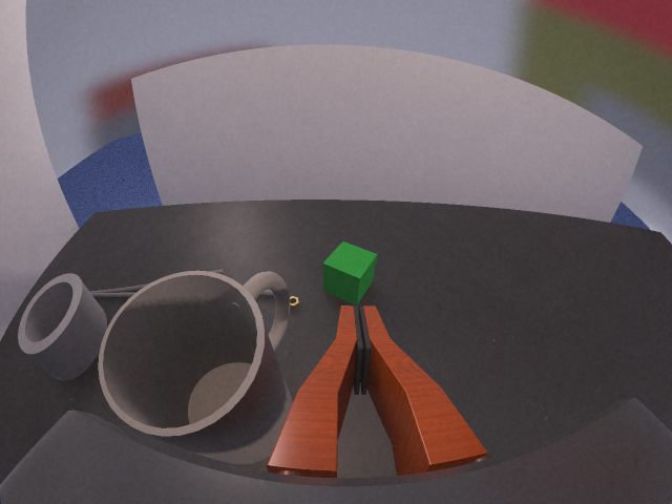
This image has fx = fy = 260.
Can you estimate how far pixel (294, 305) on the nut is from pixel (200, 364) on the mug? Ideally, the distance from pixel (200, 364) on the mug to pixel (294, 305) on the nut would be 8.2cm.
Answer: Around 9.5cm
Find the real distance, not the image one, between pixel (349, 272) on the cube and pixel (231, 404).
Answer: Around 15.2cm
